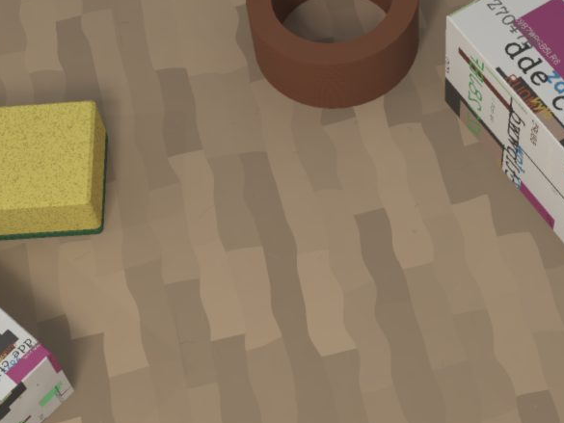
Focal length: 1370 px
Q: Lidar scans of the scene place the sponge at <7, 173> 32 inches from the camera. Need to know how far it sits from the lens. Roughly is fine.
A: Relative to the camera, the sponge at <7, 173> sits at a depth of 32 inches.
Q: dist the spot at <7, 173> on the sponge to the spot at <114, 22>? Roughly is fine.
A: Straight-line distance, the spot at <7, 173> on the sponge to the spot at <114, 22>: 6 inches.
